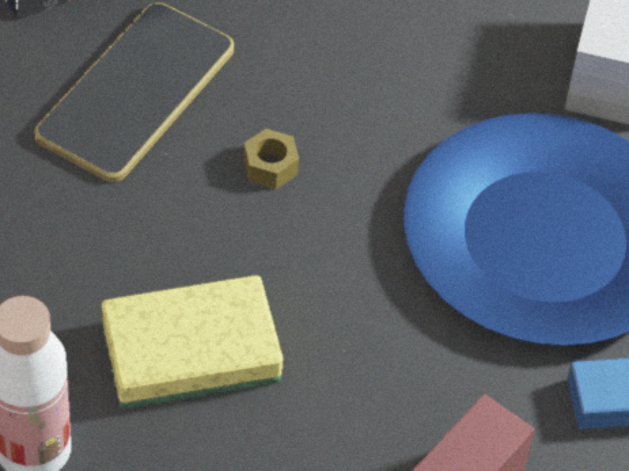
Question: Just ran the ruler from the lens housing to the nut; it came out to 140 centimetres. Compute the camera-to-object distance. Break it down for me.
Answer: Depth: about 140.0 cm (as stated)
There's nothing to calculate: the depth is 140.0 cm.
